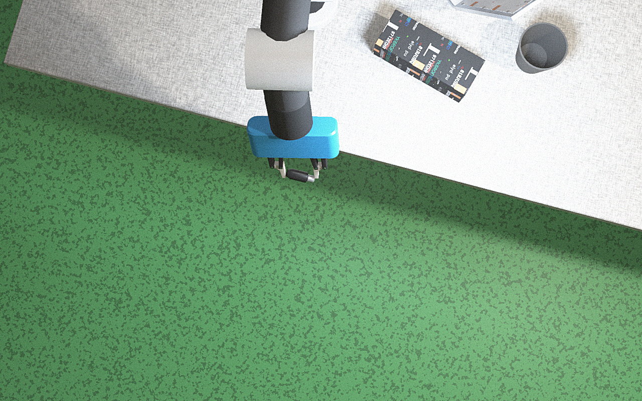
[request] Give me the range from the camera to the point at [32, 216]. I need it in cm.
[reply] 227
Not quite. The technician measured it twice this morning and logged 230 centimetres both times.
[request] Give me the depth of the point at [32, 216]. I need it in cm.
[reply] 230
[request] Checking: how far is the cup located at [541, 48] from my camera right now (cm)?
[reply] 142
